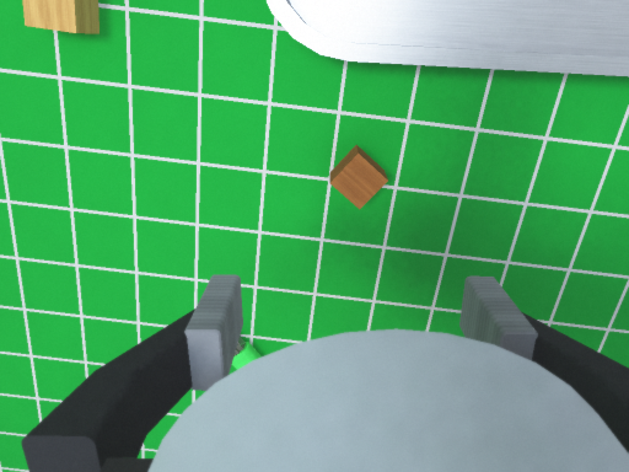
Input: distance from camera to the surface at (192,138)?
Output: approx. 25.5 cm
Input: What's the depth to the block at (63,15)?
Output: approx. 21.2 cm
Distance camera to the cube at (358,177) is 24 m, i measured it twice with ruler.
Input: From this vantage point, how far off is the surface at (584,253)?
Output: approx. 27.3 cm
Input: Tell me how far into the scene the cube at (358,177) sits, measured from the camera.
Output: About 23.9 cm, going by the photo. Is 24 m a typo?
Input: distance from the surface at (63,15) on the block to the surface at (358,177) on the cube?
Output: approx. 15.5 cm
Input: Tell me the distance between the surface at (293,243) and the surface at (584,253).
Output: approx. 16.9 cm
